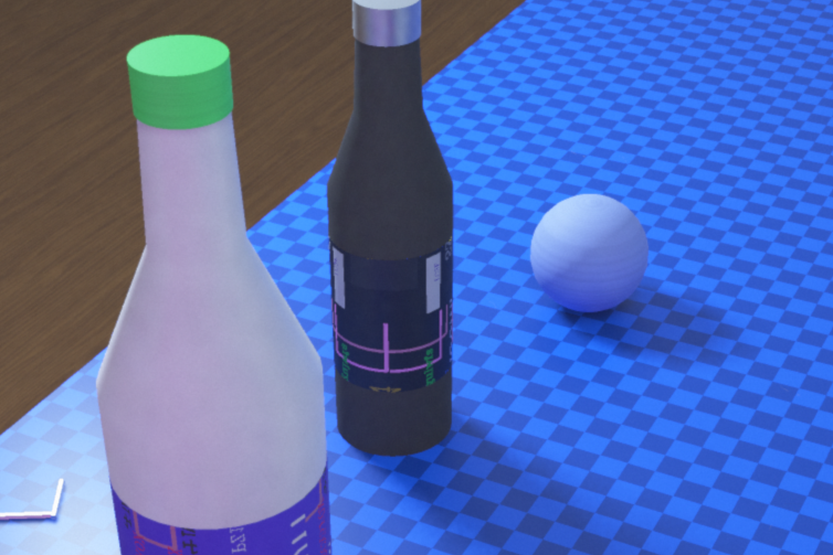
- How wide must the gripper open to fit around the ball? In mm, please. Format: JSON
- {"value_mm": 65}
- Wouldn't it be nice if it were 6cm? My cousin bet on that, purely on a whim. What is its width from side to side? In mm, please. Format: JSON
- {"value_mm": 65}
